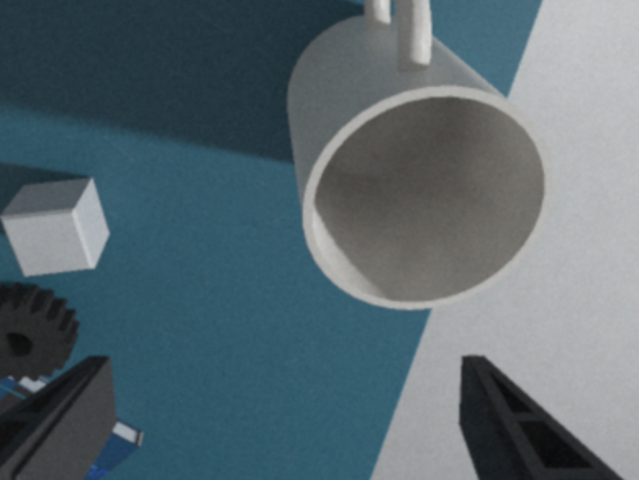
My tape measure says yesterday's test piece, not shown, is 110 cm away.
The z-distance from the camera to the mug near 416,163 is 27.8 cm.
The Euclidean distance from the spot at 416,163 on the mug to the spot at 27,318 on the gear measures 21.2 cm.
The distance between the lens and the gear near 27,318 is 29.5 cm.
